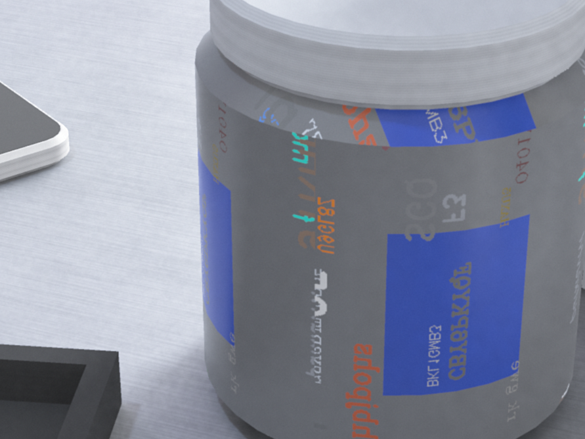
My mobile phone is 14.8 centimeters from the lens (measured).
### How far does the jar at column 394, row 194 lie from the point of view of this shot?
31.4 centimeters

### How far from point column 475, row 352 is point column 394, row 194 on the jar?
4.2 centimeters

